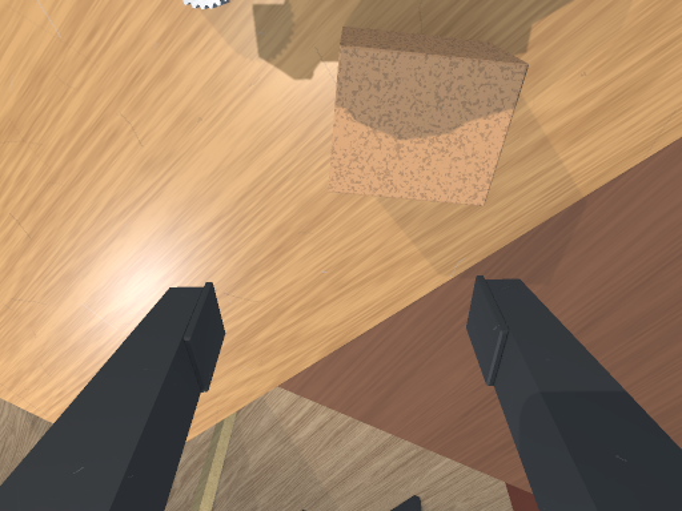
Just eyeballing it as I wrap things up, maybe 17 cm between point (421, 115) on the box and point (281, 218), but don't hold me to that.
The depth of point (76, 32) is 21 cm.
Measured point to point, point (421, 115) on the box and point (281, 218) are 12 cm apart.
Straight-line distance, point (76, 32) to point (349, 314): 23 cm.
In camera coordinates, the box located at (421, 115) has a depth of 17 cm.
